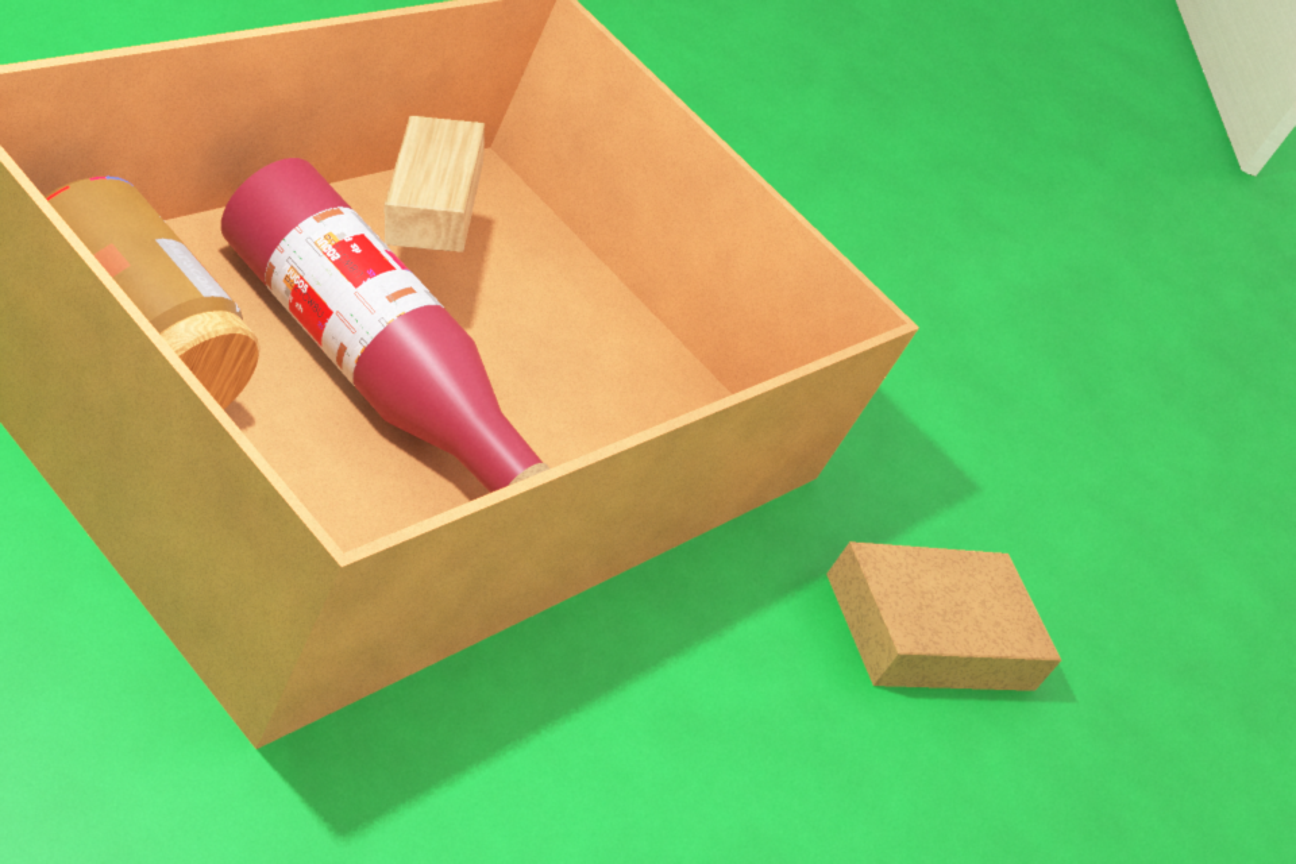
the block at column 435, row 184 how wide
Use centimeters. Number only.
4.5
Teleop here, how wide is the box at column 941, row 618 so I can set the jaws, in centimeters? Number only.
11.2
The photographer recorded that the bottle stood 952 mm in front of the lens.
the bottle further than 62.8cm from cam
Yes.
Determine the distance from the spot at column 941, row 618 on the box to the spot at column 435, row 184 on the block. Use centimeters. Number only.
35.5
